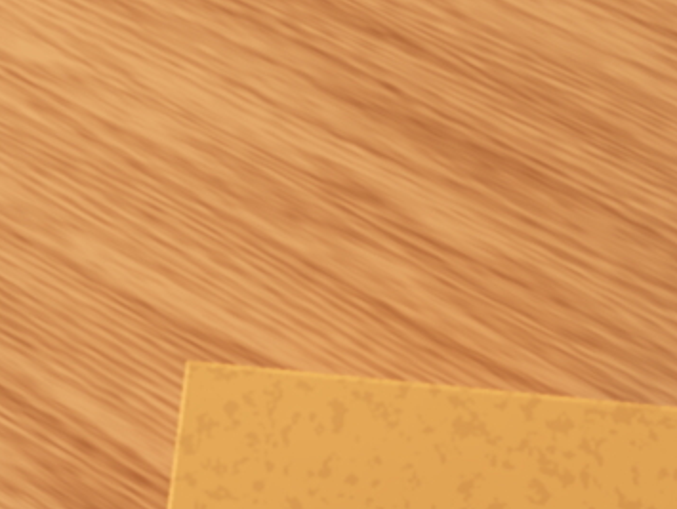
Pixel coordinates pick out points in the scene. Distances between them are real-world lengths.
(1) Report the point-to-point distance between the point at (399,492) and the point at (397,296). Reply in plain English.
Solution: The Euclidean distance from the point at (399,492) to the point at (397,296) measures 89 mm.
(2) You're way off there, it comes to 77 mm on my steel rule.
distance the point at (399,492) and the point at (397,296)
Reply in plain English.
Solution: The segment joining the point at (399,492) and the point at (397,296) has a length of 77 mm.
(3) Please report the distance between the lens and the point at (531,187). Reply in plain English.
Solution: The range from the camera to the point at (531,187) is 181 mm.
